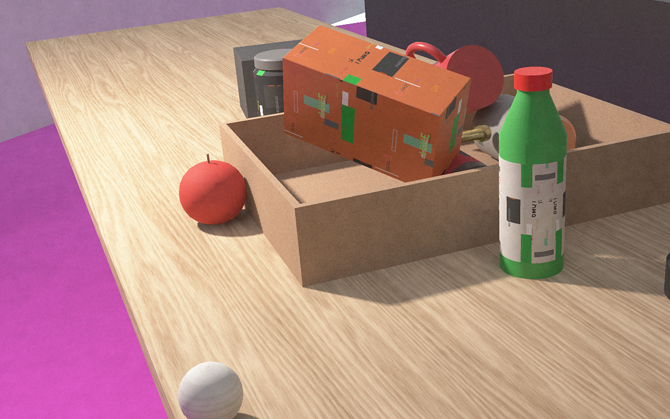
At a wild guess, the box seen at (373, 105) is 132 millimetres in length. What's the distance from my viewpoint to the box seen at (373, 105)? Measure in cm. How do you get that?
True span ≈ 18.4 cm
Opposite edges: (283, 76), (461, 138)
Apparent span = √((461 − 283)² + (138 − 76)²) = 188 px
Focal length ≈ 840 px
Depth = focal length × true span ÷ apparent span = 840 × 18.4 ÷ 188 = 82.2 cm
